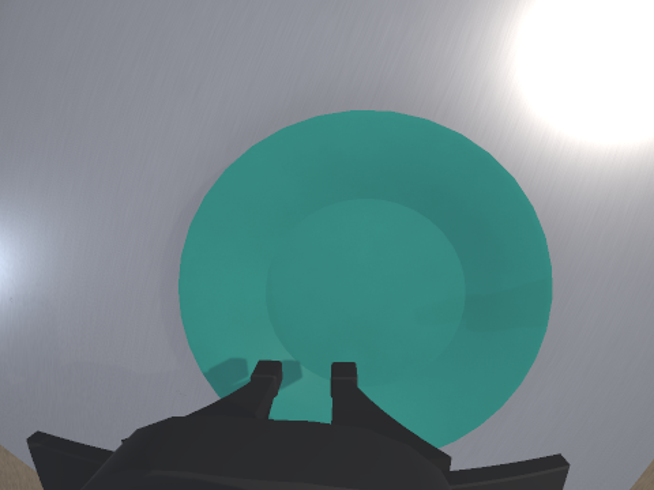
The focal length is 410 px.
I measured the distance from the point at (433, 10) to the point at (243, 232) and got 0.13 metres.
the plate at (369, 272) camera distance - 0.18 metres
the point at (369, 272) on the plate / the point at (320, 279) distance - 0.02 metres
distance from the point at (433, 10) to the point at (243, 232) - 0.13 metres
